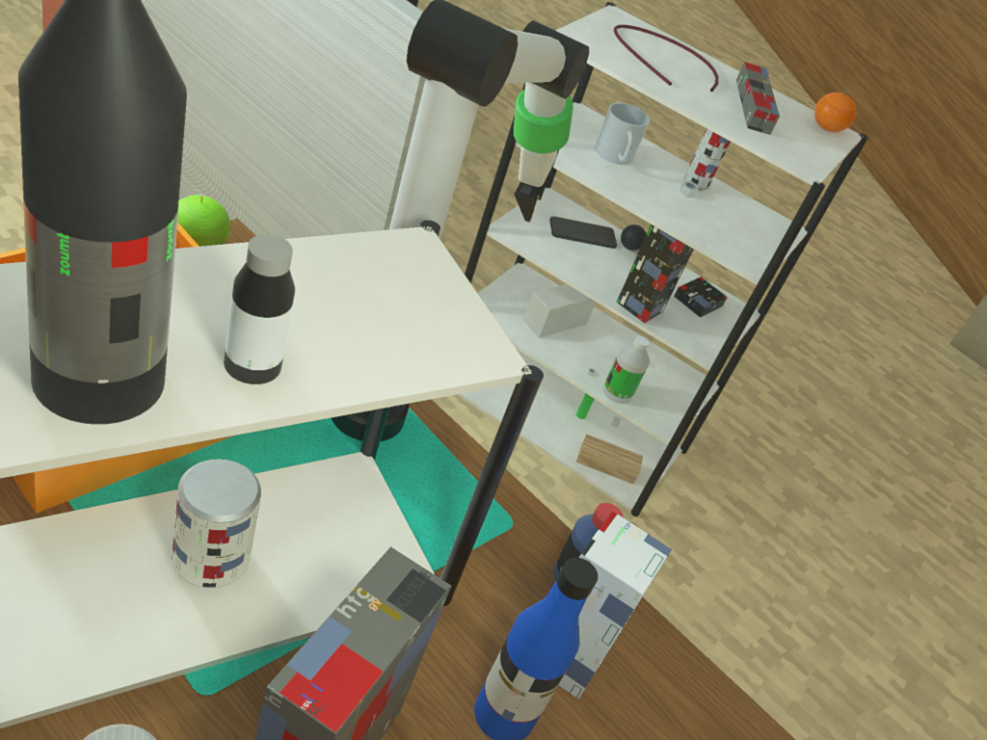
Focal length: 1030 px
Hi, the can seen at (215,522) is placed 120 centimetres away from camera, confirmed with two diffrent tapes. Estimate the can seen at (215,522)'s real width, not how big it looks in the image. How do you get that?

Distance from the camera = 120.0 cm (as stated)
Opposite edges: (176, 519), (254, 527)
Size in the image = sqrt((254 - 176)**2 + (527 - 519)**2) = 78 px
Physical size = distance from the camera * size in the image / focal length = 120.0 * 78 / 1030 = 9.1 cm
